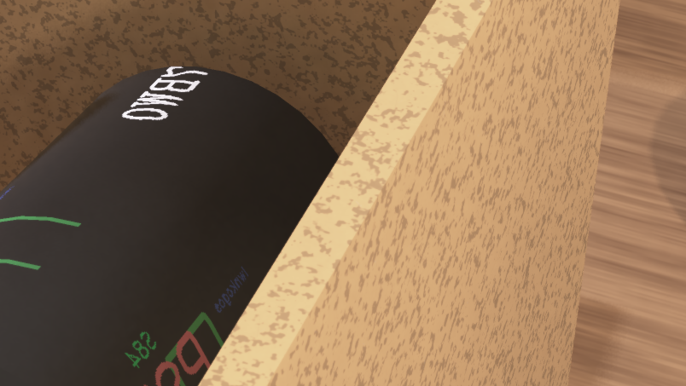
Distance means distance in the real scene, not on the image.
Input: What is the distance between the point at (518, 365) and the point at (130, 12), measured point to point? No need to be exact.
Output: 0.13 m.
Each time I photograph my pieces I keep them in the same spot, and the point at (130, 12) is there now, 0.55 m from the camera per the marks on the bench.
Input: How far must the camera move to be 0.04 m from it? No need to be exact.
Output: 0.51 m.
